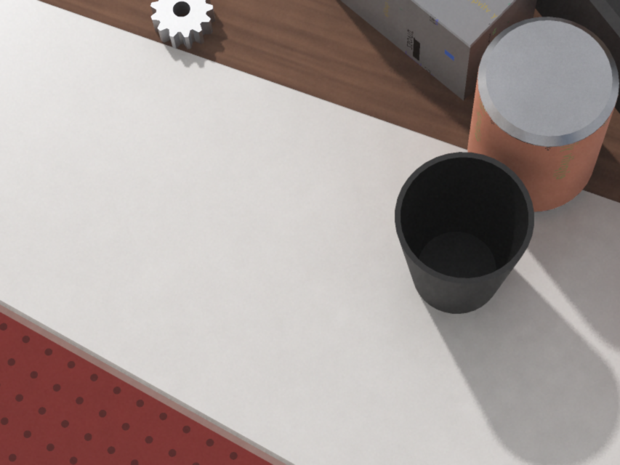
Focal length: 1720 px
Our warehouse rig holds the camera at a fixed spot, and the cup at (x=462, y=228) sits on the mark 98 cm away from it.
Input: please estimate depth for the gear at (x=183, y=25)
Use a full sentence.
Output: The gear at (x=183, y=25) sits 101.4 cm from the camera.
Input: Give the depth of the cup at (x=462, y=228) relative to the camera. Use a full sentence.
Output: In camera coordinates, the cup at (x=462, y=228) has a depth of 98 cm.
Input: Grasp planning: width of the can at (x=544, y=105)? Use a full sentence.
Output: The width of the can at (x=544, y=105) is 7.2 cm.
